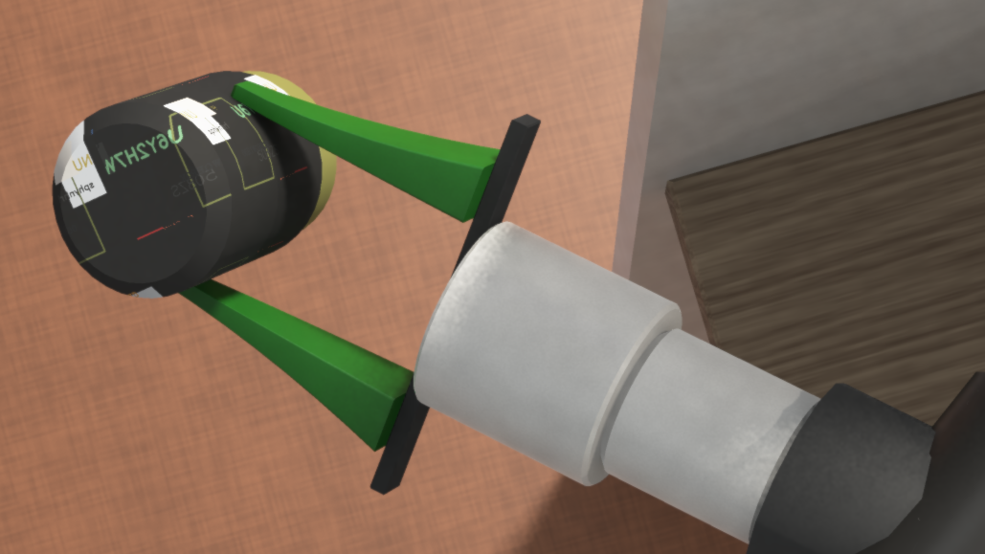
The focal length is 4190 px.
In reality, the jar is 0.06 m wide.
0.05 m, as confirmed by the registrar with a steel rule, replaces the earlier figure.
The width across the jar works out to 0.05 m.
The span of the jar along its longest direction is 0.07 m.
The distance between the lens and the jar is 1.07 m.
